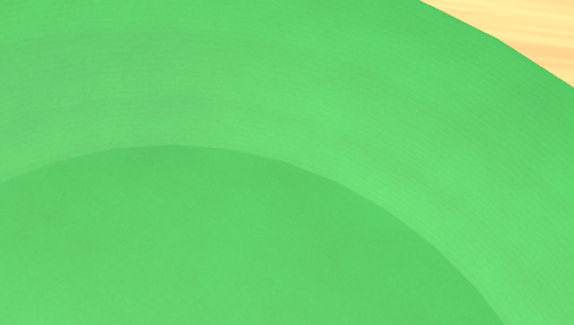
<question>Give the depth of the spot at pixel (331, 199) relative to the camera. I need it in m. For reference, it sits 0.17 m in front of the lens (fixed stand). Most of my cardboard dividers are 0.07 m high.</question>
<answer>0.17 m</answer>
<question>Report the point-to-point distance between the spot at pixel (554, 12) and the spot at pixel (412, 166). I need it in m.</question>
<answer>0.09 m</answer>
